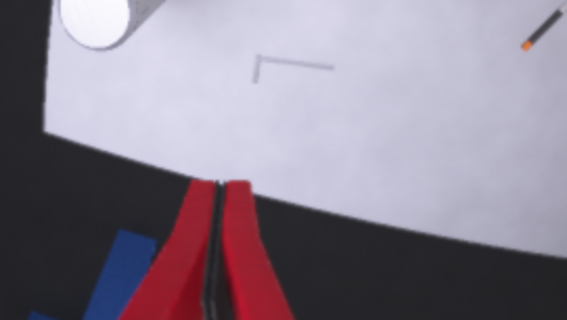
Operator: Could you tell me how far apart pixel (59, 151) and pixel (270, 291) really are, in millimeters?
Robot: 1508 millimeters
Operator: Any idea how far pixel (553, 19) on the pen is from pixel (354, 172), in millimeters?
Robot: 256 millimeters
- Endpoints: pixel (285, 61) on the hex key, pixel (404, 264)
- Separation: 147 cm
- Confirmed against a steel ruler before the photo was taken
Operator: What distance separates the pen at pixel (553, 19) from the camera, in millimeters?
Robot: 352 millimeters
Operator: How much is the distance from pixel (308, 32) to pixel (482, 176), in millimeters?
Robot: 261 millimeters
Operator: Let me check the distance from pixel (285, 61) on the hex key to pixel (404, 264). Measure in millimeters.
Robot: 1470 millimeters
